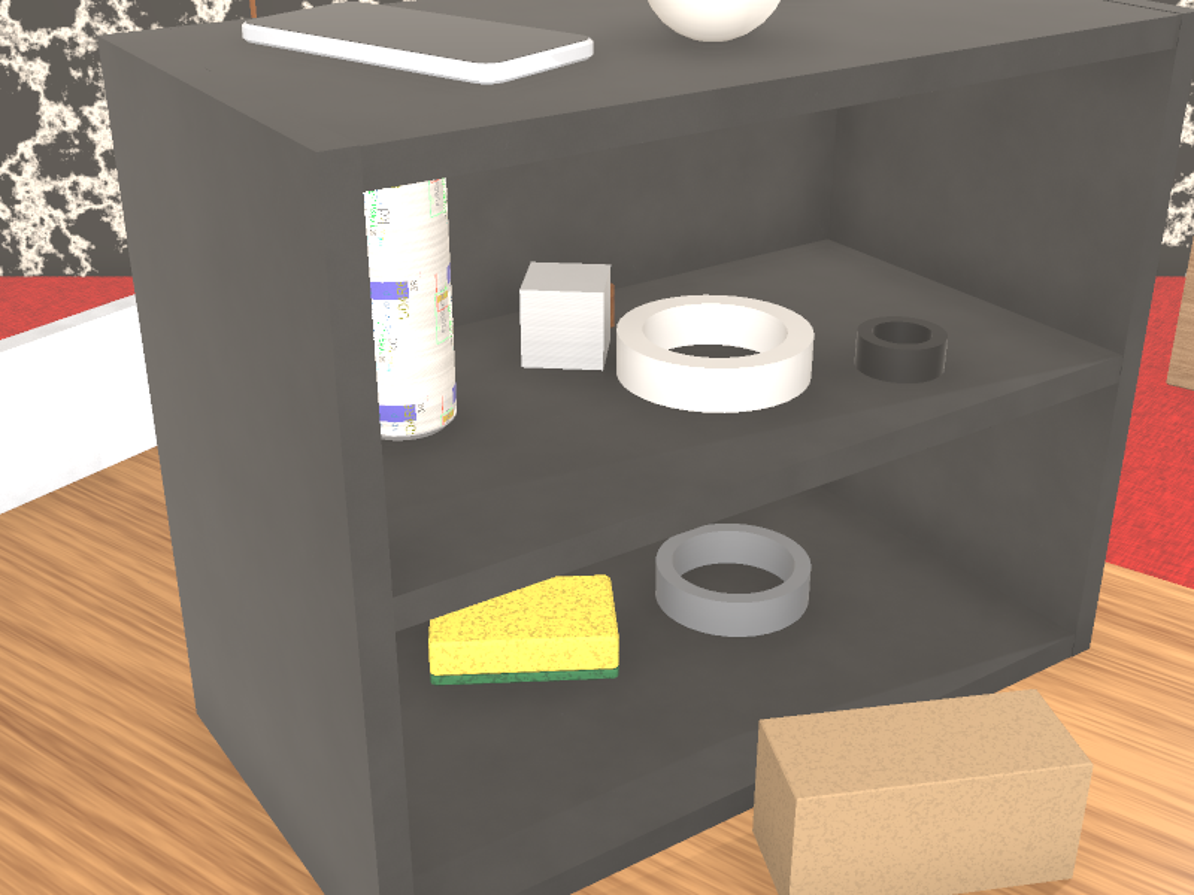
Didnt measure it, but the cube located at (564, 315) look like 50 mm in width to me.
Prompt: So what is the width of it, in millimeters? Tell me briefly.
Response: 46 mm wide.

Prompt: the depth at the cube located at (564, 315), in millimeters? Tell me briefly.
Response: Estimated at 775 mm.

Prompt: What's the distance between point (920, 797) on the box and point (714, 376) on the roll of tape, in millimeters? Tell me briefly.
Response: Around 222 mm, point to point.

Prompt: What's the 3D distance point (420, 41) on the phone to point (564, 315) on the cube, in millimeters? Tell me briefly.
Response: Around 191 mm, point to point.

